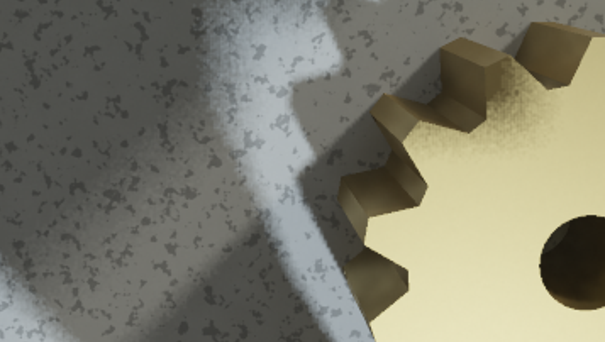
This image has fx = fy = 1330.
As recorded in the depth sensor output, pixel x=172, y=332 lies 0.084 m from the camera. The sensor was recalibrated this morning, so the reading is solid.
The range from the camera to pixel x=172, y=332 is 0.084 m.
